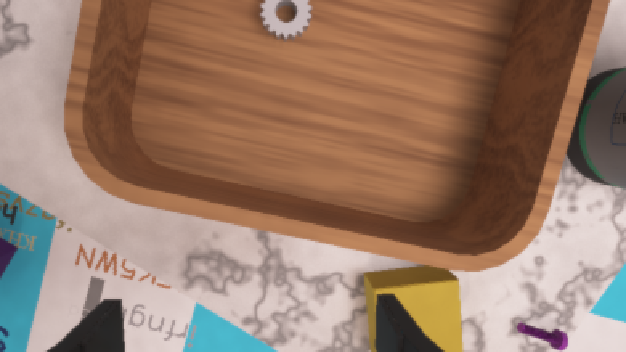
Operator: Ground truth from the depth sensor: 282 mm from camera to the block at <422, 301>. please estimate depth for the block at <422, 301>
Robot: 282 mm
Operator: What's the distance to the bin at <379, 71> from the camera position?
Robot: About 289 mm
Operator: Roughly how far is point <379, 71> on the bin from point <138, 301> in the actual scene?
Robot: About 222 mm
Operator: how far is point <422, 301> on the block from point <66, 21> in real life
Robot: About 283 mm
